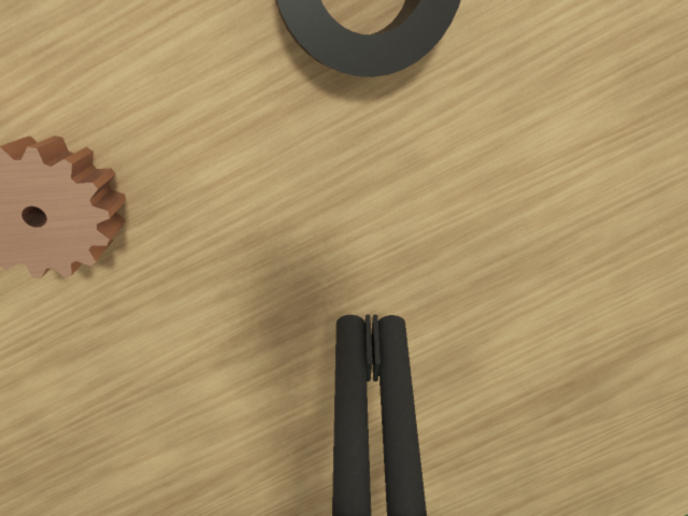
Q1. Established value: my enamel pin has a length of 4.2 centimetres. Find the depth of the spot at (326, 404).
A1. Around 21.3 centimetres.

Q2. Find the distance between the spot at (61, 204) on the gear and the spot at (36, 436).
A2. Around 12.2 centimetres.

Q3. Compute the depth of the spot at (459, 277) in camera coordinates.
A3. Around 19.3 centimetres.

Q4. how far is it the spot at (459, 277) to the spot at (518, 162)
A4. Around 5.3 centimetres.

